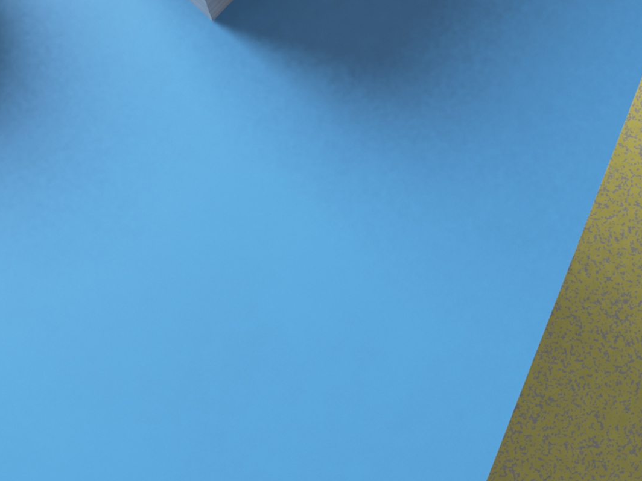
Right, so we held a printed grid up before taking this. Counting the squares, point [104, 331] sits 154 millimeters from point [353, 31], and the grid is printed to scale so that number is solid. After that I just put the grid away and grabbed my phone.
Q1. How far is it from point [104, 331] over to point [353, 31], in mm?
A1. 154 millimeters

